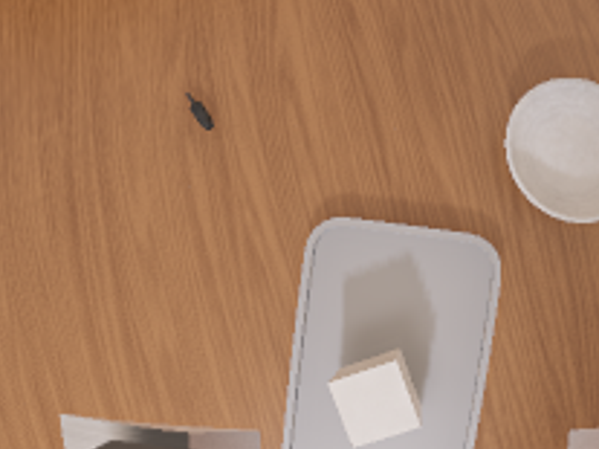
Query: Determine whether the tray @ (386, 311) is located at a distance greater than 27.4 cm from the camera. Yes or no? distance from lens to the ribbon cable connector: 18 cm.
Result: Yes.
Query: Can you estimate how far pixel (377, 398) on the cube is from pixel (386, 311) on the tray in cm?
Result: Roughly 6.6 cm.
